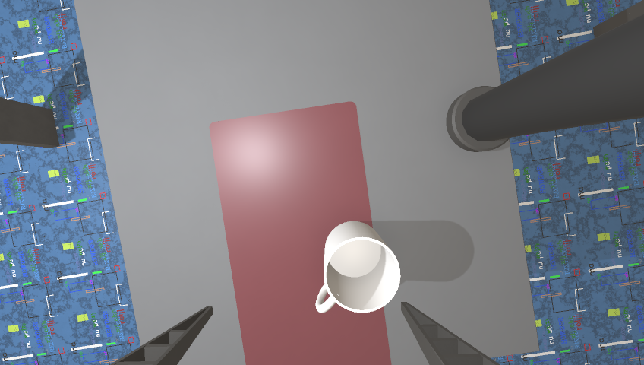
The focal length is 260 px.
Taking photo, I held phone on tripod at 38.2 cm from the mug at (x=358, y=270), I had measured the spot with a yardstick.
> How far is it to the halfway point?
19.1 cm
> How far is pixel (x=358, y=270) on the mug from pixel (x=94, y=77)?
49.1 cm
